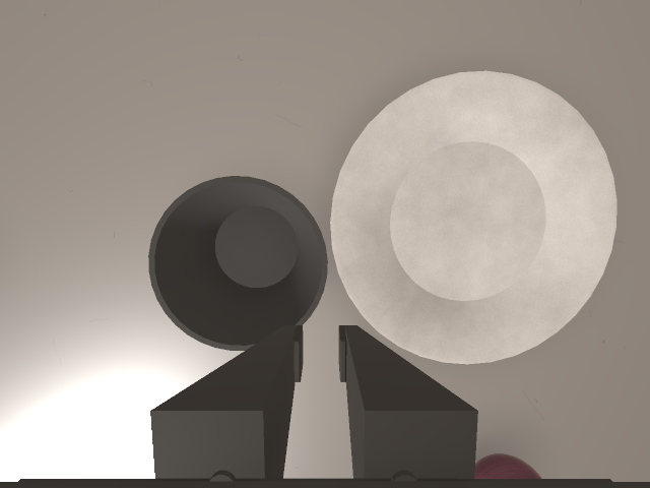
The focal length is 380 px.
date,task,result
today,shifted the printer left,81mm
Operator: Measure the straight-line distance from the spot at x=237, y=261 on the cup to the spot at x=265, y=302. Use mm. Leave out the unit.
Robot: 40
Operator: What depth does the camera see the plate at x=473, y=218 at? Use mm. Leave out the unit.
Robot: 269
